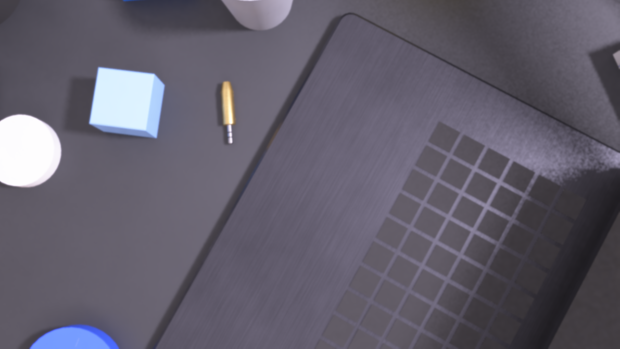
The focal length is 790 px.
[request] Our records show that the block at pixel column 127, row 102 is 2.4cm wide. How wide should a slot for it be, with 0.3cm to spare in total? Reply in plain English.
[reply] That would be 2.7cm.
